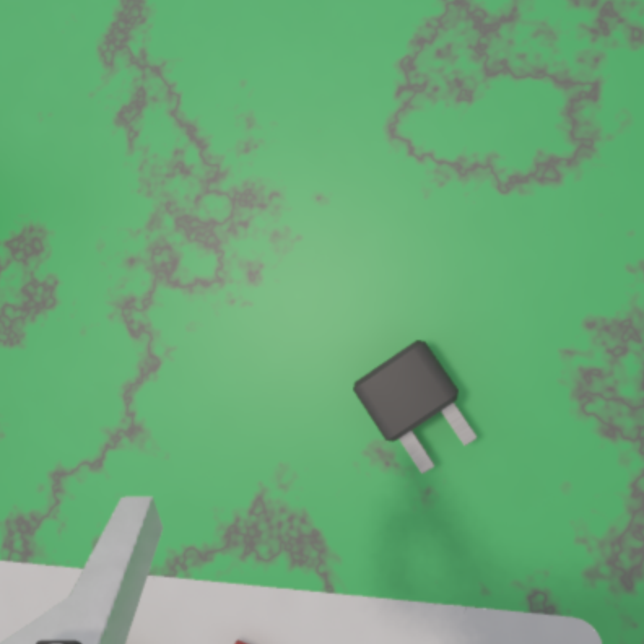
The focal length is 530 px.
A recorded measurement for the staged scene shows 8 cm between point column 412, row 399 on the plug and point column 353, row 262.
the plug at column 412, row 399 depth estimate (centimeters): 26
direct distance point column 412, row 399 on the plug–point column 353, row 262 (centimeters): 8
